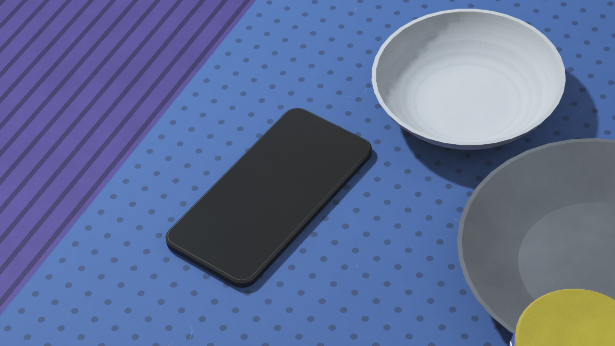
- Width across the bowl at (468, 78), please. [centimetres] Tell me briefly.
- Around 13.7 centimetres across.
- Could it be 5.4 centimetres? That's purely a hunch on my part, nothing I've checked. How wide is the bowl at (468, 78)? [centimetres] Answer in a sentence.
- I'd say 13.7 centimetres.
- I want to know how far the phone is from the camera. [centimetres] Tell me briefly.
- Looks like 110.2 centimetres.
